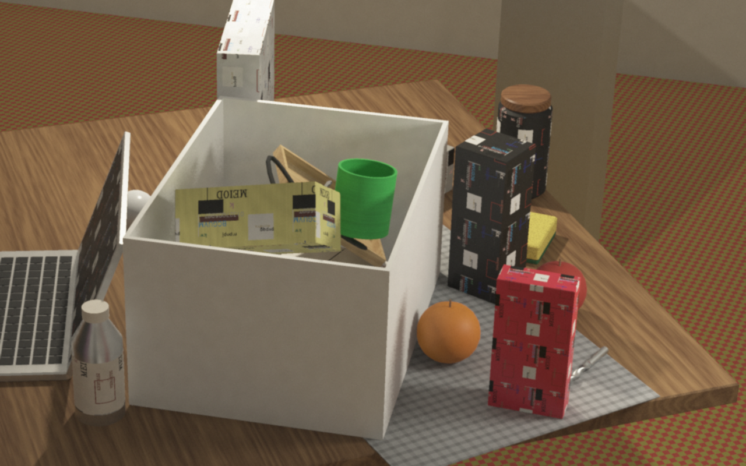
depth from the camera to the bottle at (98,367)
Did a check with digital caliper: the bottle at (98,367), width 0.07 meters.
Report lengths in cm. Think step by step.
Real size ≈ 7.0 cm (from the question)
Opposite edges: (72, 364), (123, 361)
Size in the image = sqrt((123 - 72)^2 + (364 - 361)^2) = 51 px
Focal length ≈ 1790 px
Depth = focal length * real size / size in the image = 1790 * 7.0 / 51 = 245.7 cm
